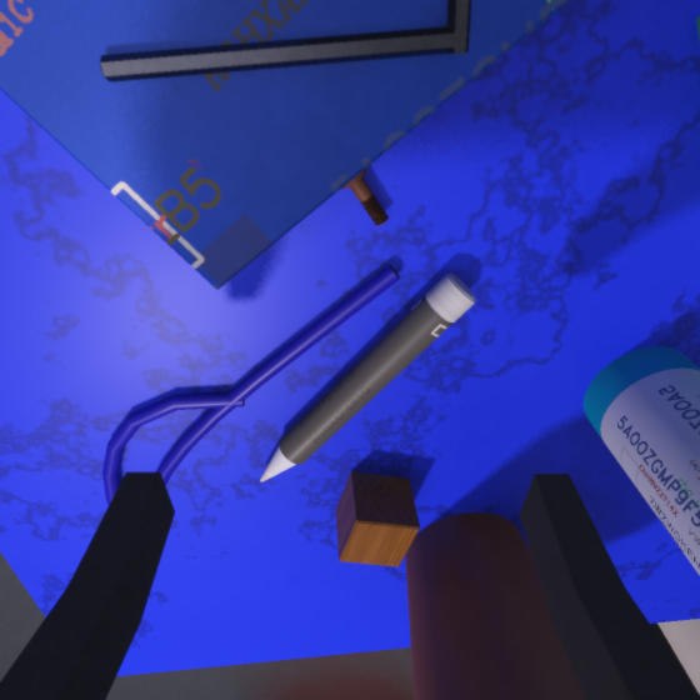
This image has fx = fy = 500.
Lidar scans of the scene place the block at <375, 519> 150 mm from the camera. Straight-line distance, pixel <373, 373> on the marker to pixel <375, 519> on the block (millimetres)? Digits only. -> 49
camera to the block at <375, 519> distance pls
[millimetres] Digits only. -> 150
